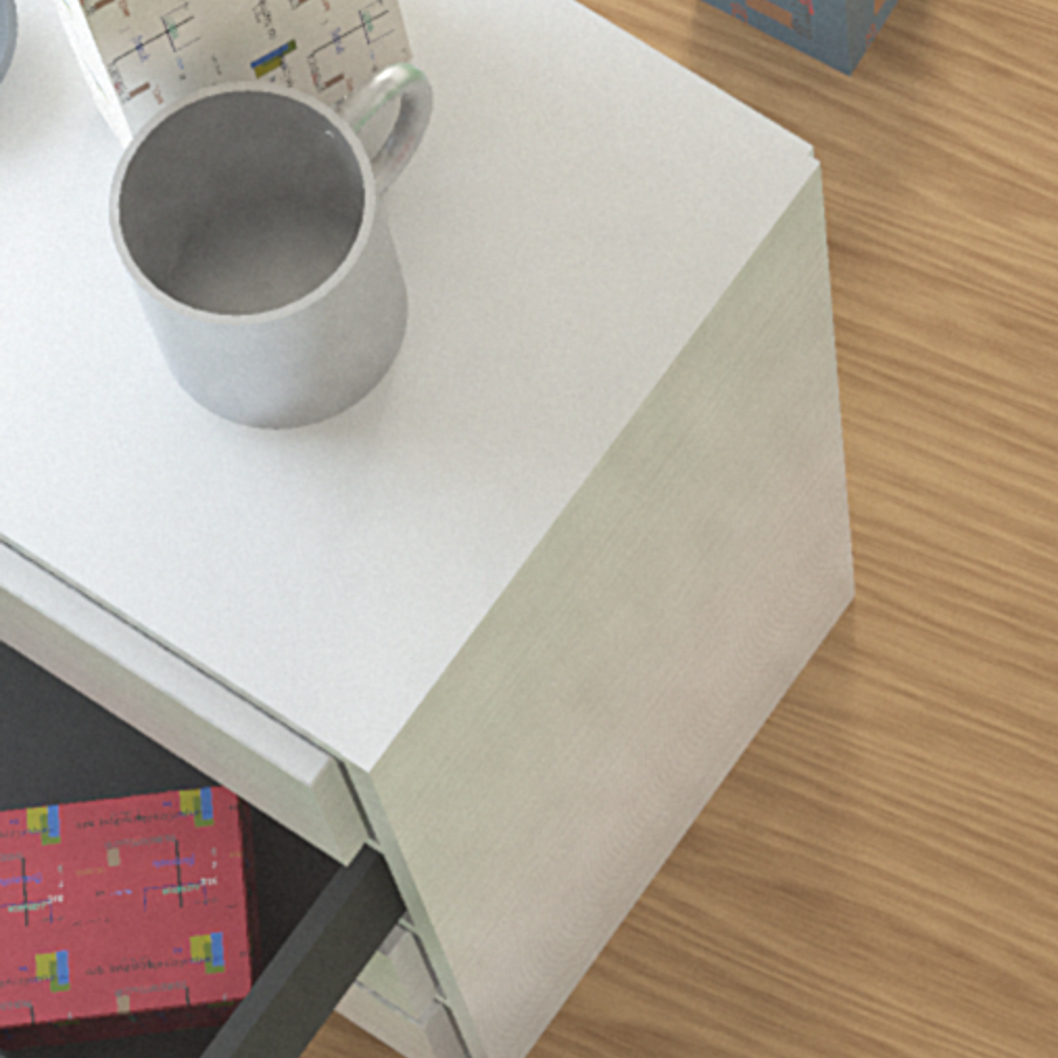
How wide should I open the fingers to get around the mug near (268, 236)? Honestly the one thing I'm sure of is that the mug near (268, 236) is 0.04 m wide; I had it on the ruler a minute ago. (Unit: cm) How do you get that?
True size ≈ 4.0 cm (given)
Answer: 4.0 cm
